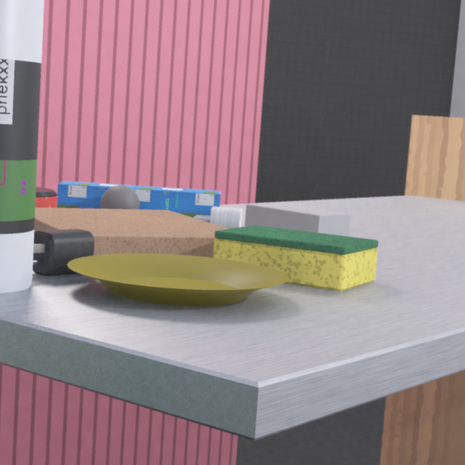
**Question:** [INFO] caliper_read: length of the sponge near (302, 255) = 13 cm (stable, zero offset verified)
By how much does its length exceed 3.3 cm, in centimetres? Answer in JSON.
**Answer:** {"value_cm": 9.7}

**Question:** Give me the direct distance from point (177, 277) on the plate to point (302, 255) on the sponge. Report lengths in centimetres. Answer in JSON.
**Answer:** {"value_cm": 9.9}

